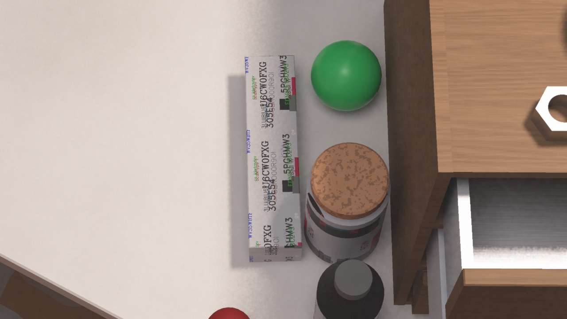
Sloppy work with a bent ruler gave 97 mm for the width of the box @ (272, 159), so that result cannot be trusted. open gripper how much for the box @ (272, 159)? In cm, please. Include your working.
Depth ≈ 107.9 cm
Edge pixels: (246, 159), (298, 158)
Apparent size = √((298 - 246)² + (159 - 158)²) = 52 px
Focal length ≈ 1190 px
True size = depth × apparent size / focal length = 107.9 × 52 / 1190 = 4.7 cm
